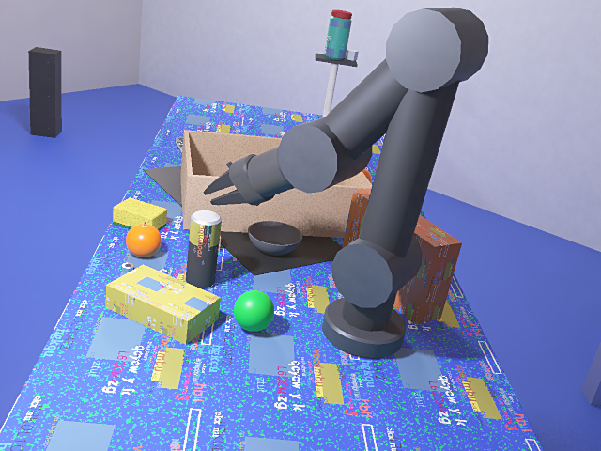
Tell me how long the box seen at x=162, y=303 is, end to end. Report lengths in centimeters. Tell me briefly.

About 17.4 centimeters.

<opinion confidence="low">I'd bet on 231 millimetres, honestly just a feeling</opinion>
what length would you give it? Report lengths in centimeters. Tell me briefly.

Around 17.4 centimeters long.

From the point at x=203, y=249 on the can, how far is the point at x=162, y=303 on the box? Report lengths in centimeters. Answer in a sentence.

It's about 14 centimeters.

